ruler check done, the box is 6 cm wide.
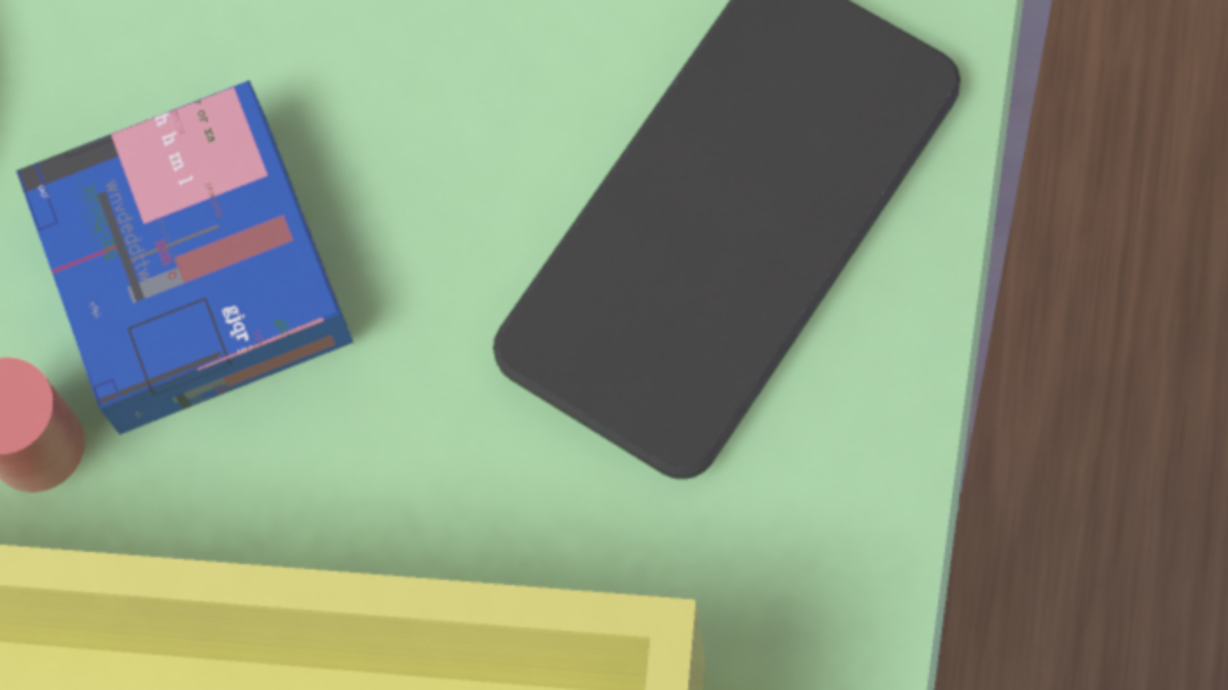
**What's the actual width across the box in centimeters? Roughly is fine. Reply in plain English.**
6 cm wide.

